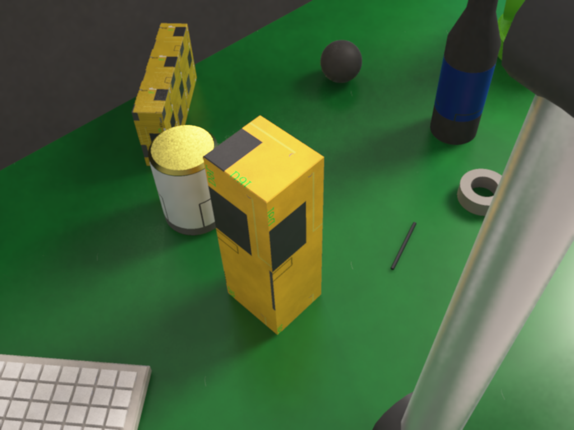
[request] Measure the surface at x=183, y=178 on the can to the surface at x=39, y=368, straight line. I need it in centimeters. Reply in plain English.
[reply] Somewhere around 23.3 cm.
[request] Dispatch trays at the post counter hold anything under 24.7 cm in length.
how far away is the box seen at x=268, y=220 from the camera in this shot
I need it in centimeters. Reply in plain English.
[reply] Somewhere near 52 cm.
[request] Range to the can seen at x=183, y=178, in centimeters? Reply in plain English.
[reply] 67 cm, roughly.
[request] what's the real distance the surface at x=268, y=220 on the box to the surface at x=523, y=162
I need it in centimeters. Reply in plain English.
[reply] They're about 27.9 cm apart.
